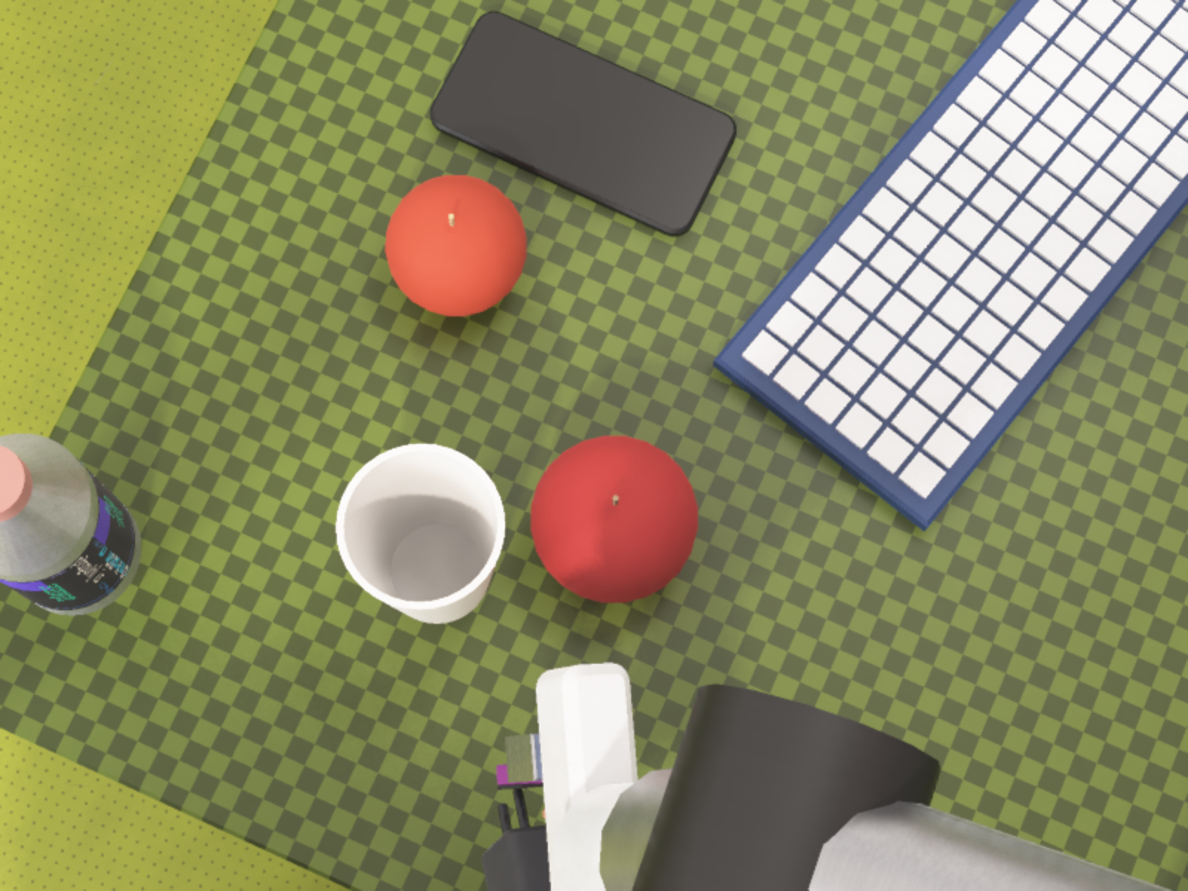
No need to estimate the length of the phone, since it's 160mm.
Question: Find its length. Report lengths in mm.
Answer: 160mm

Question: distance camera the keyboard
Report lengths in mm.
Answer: 1149mm

